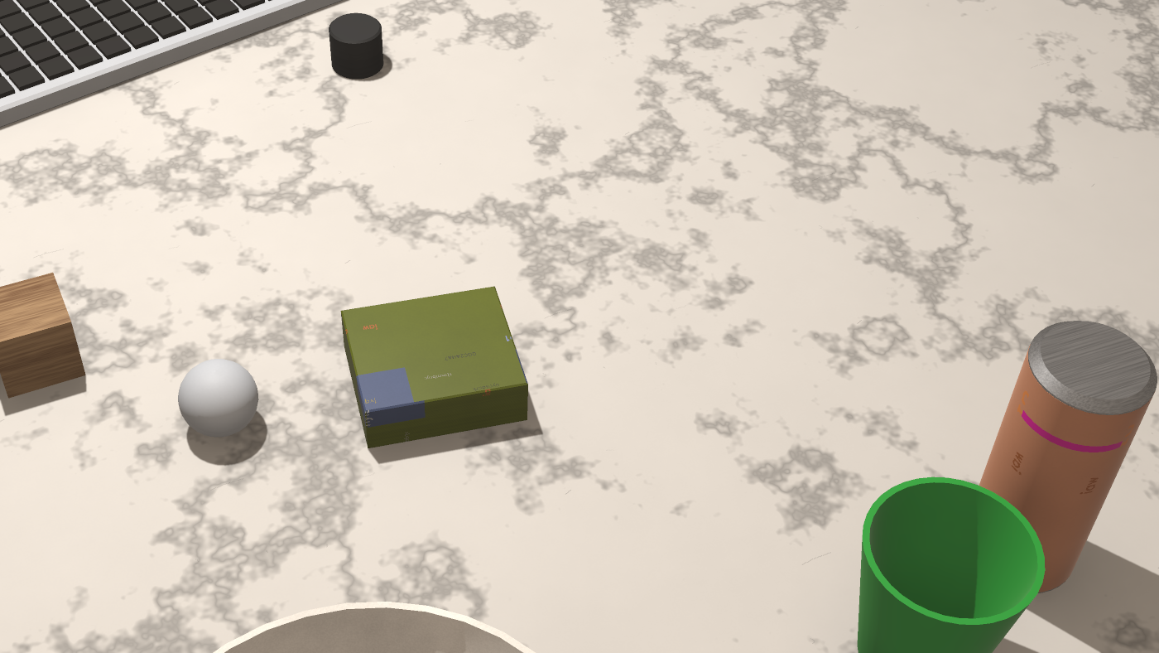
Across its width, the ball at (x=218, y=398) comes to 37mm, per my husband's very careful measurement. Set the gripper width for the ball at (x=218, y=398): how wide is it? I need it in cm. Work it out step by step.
Real span = 3.7 cm, as given
So the width is 3.7 cm.
